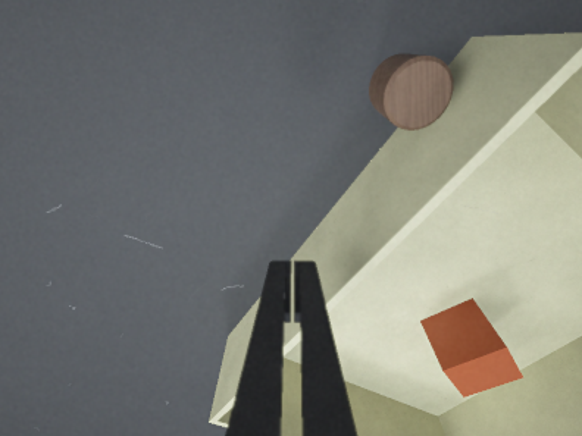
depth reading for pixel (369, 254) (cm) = 11.1
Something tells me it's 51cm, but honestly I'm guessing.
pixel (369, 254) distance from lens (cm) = 11.1
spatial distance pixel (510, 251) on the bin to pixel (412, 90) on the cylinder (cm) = 13.4
